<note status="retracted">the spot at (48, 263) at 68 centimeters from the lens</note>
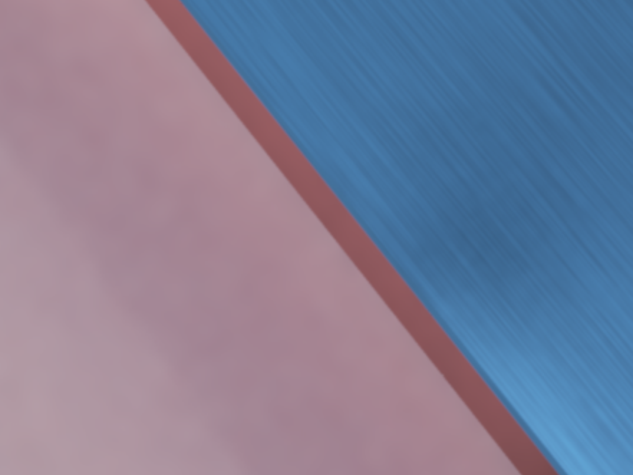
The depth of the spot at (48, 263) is 29 centimeters.
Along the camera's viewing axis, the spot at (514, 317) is 15 centimeters out.
